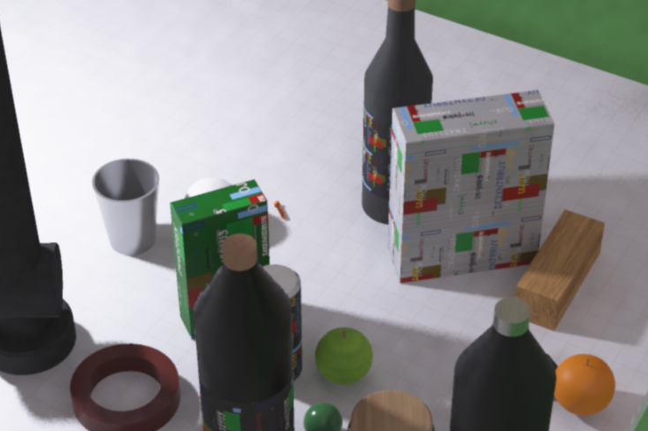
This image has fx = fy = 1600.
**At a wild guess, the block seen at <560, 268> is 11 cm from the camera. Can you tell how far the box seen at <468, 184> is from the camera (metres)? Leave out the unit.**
1.71

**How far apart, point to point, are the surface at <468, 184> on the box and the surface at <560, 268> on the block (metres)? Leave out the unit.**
0.14

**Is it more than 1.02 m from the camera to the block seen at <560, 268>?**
Yes.

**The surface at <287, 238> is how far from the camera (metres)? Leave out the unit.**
1.84

